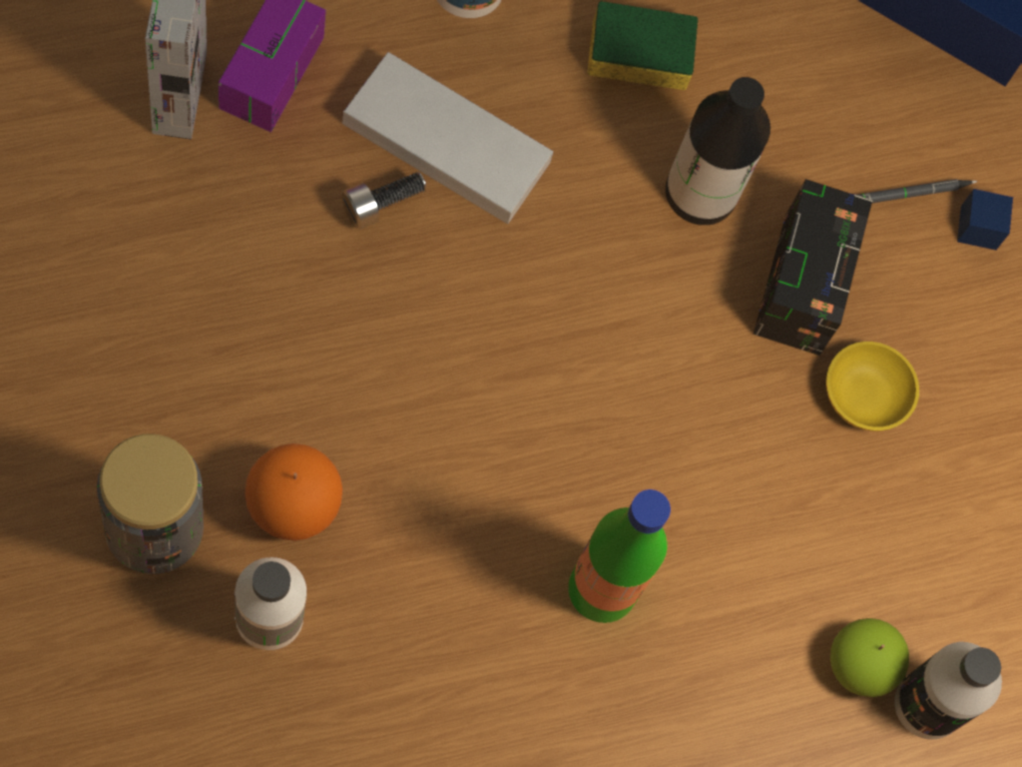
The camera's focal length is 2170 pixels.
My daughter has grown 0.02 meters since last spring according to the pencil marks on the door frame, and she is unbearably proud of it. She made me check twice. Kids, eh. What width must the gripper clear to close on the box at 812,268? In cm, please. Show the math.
Depth ~ 191.4 cm
Edges: (775, 256), (853, 278)
Apparent size = sqrt((853 - 775)**2 + (278 - 256)**2) = 81 px
Physical size = depth * apparent size / focal length = 191.4 * 81 / 2170 = 7.1 cm
